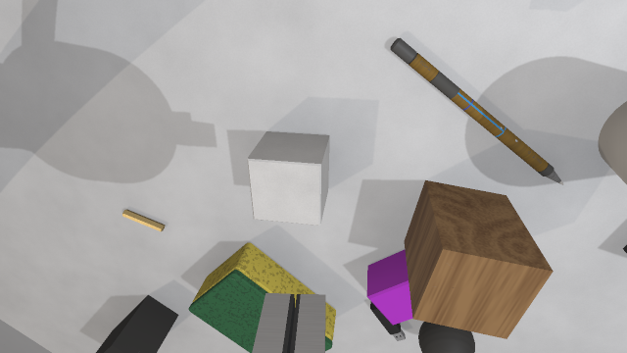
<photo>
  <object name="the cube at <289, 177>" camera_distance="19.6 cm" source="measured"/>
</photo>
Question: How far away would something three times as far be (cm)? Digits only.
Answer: 58.8

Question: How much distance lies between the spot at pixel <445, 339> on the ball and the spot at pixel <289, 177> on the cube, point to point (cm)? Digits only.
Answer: 17.9

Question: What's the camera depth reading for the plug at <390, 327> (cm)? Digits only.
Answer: 29.3

